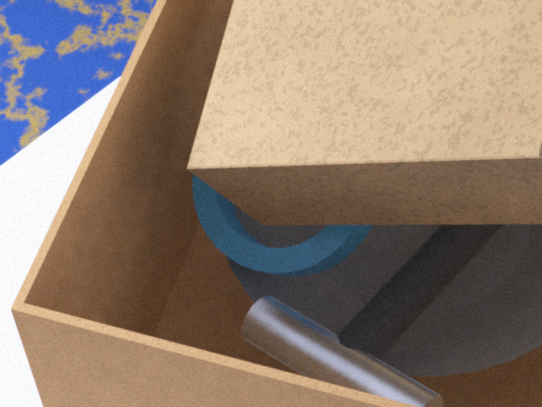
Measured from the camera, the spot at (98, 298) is 81 cm away.
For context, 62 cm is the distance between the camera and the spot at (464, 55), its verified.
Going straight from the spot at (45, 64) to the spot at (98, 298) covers 132 cm.
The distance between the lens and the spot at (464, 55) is 62 cm.
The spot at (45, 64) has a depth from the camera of 202 cm.
